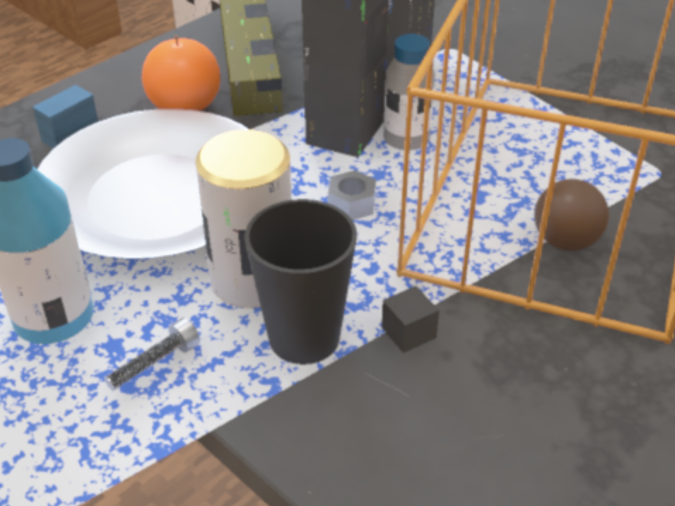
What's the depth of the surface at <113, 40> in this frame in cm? 244.8 centimeters
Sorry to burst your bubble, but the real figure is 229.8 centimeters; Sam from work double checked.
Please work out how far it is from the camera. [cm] 229.8 centimeters
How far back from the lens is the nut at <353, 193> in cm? 74.9 centimeters
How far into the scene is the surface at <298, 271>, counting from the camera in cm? 54.8 centimeters
